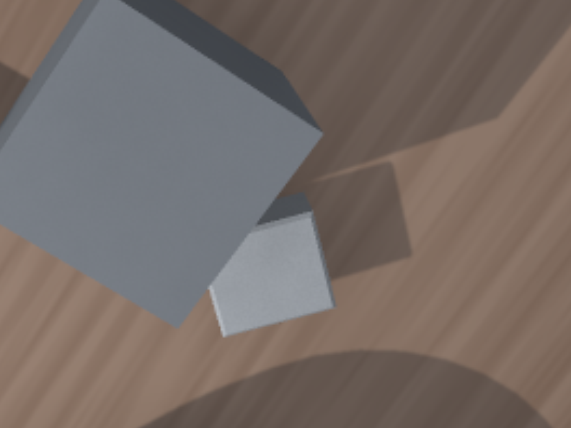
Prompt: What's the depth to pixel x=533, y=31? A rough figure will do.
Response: 28cm

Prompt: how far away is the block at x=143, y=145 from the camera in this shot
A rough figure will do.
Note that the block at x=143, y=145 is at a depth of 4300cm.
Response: It looks closer to 21cm, so I'd double-check that 4300cm.

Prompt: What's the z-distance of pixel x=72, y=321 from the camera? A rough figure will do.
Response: 29cm

